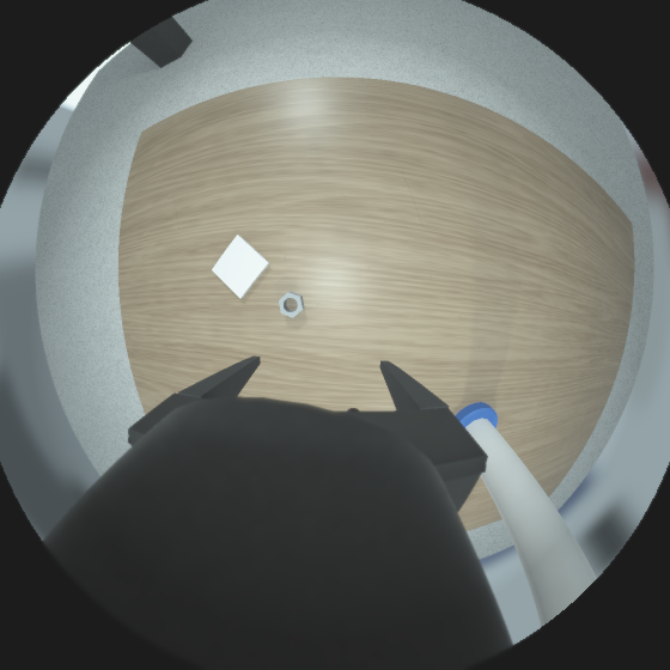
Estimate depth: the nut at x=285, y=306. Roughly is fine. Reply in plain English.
Maybe 25 centimeters.
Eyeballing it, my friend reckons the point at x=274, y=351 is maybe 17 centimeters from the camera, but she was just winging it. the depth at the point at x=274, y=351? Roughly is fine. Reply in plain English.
I'd say 27 centimeters.
